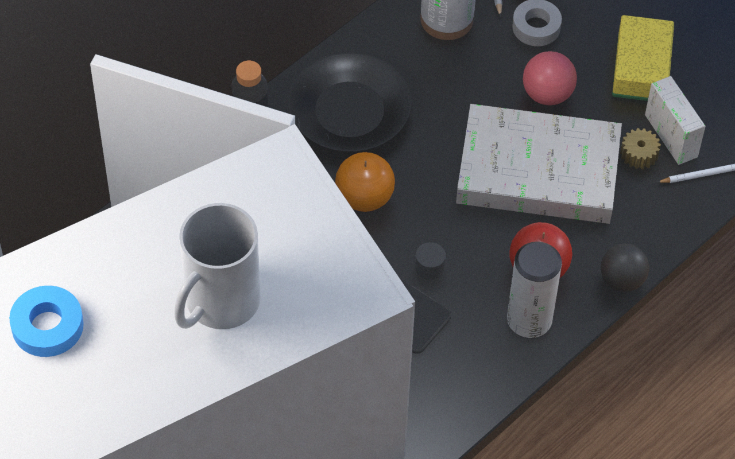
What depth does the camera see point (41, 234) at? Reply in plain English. It's roughly 10.4 ft from the lens.
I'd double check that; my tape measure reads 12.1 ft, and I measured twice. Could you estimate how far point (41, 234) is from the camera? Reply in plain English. The answer is 12.1 ft.
